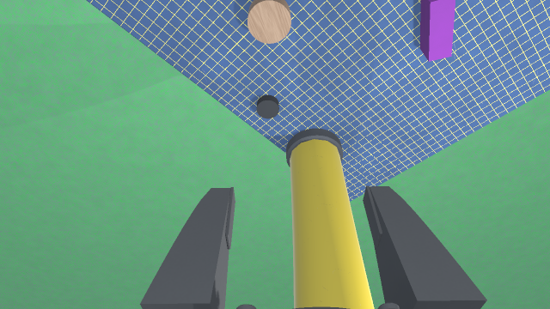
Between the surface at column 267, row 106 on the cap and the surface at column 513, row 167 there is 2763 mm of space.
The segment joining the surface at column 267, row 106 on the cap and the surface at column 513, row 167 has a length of 2763 mm.
